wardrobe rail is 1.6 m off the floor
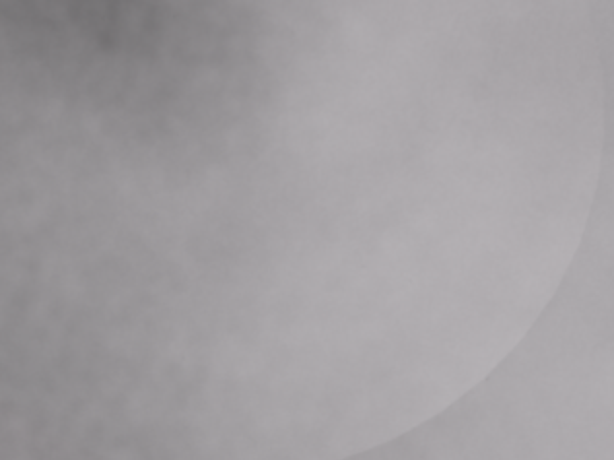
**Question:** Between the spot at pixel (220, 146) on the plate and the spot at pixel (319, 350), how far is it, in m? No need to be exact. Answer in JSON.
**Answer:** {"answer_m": 0.05}

